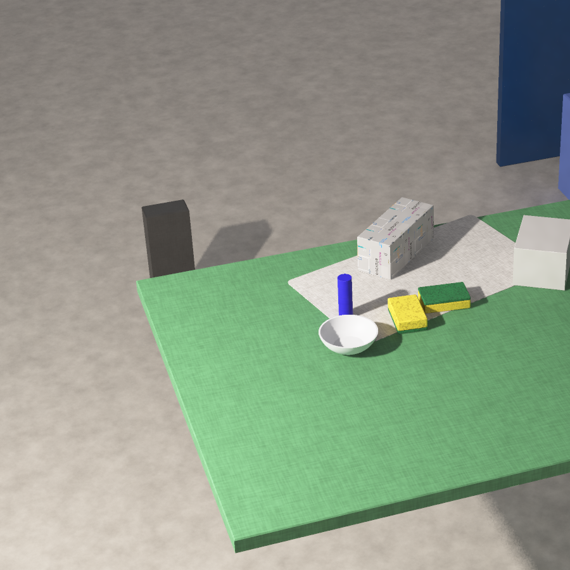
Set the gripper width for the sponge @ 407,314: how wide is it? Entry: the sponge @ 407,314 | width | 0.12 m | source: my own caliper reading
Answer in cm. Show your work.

True span = 12.0 cm (your figure)
So the width is 12.0 cm.
